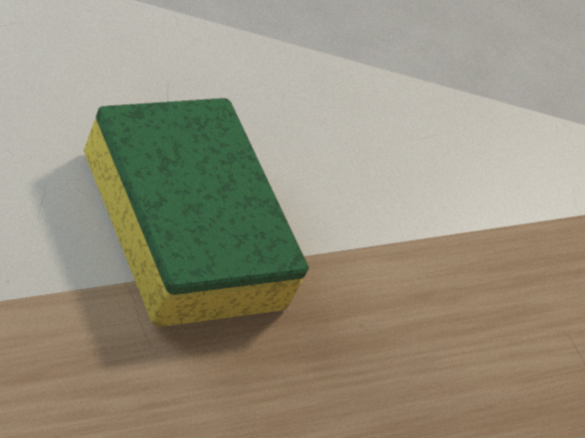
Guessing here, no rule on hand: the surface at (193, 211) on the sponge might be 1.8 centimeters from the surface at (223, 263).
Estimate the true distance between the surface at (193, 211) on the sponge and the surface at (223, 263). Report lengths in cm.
~2.5 centimeters
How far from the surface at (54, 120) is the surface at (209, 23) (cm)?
~10 centimeters
